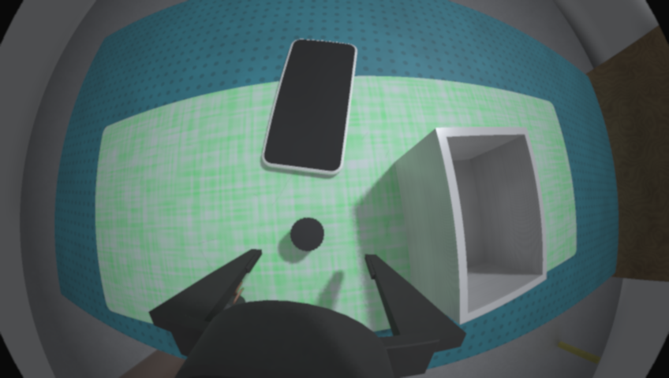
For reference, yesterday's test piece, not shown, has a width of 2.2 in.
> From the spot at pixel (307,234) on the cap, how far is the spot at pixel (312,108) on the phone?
Roughly 4.4 in.
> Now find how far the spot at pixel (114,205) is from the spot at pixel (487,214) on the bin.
Roughly 16.3 in.
